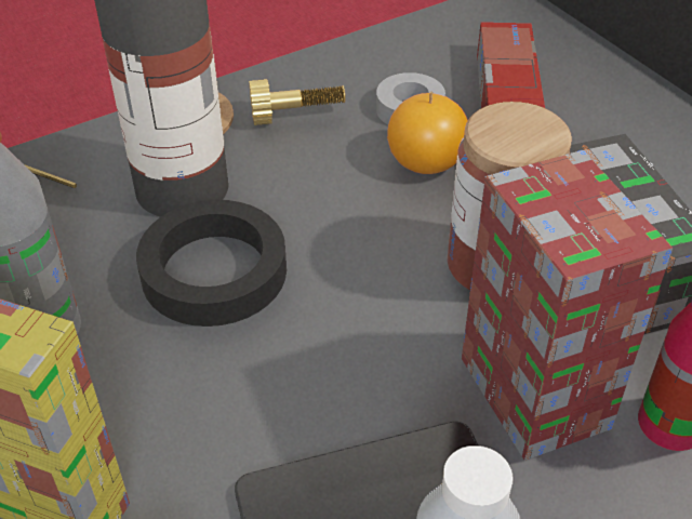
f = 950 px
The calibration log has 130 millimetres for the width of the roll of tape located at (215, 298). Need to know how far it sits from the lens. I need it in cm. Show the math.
True span ~ 13.0 cm (from the question)
Edge pixels: (136, 263), (285, 263)
Span in pixels = 285 - 136 = 149 px
Depth = focal length * true span / span in pixels = 950 * 13.0 / 149 = 82.9 cm
